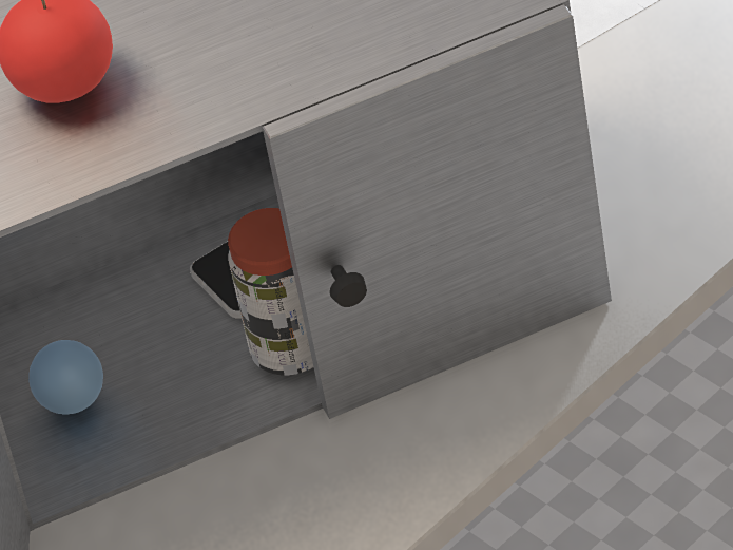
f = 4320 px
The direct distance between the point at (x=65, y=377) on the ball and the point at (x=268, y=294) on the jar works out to 0.17 m.
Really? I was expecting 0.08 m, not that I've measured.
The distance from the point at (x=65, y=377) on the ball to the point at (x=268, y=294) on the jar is 0.17 m.
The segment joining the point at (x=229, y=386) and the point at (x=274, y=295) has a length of 0.11 m.
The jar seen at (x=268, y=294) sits 3.22 m from the camera.
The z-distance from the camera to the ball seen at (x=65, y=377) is 3.26 m.
